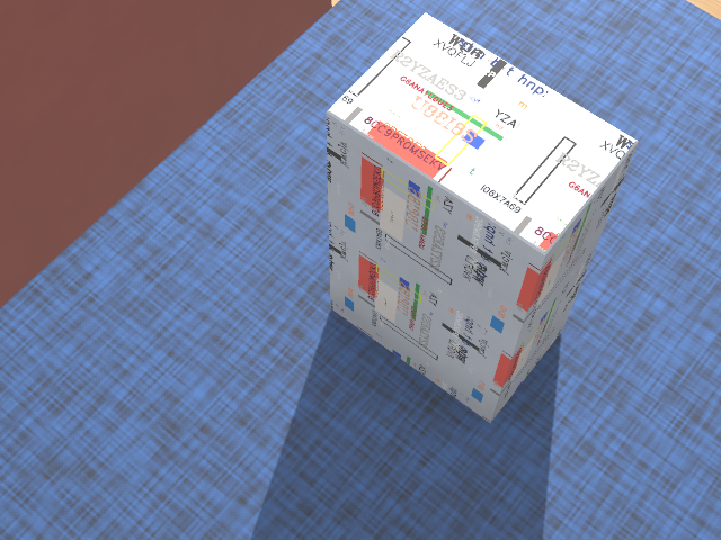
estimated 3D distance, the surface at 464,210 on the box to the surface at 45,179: 431 mm
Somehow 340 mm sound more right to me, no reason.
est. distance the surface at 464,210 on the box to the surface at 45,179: 431 mm
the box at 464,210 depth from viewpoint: 392 mm
